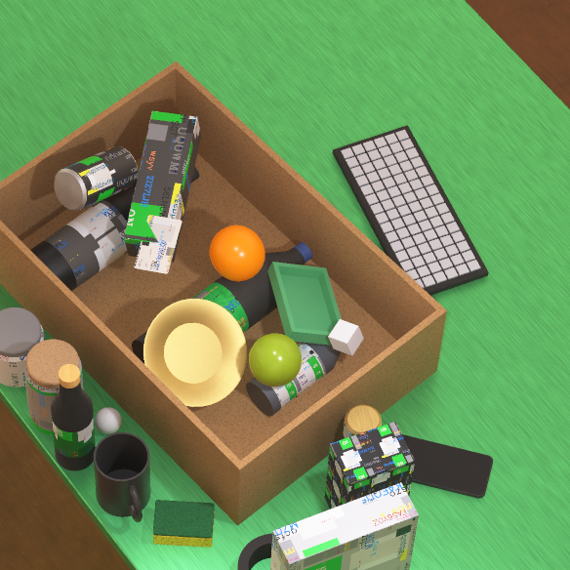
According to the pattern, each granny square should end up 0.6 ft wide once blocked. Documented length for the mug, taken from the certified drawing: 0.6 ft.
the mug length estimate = 0.6 ft
